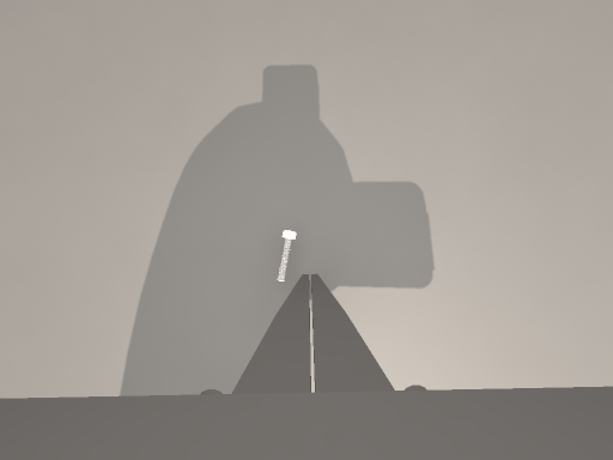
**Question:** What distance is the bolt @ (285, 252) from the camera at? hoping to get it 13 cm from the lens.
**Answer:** 13.1 cm

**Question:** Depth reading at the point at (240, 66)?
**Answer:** 15.6 cm

